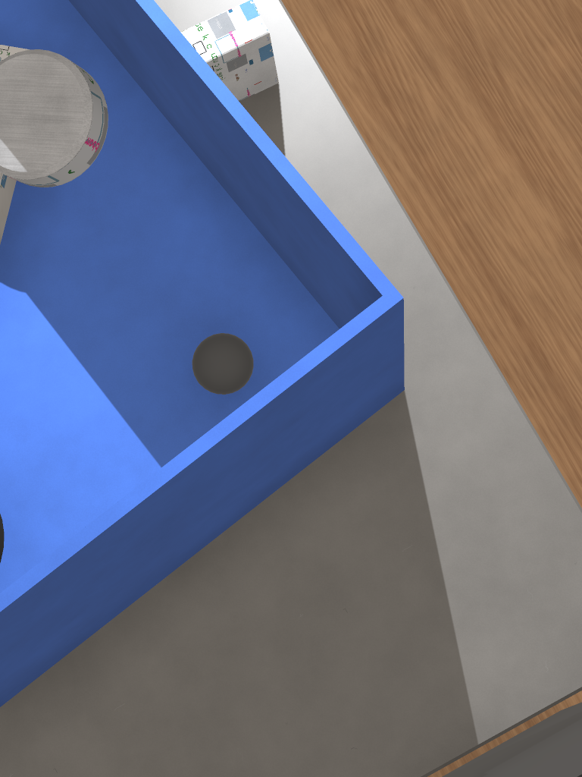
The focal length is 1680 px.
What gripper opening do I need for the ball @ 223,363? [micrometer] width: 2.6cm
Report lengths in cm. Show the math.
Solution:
Real span = 2.6 cm (from the question)
Answer: 2.6 cm
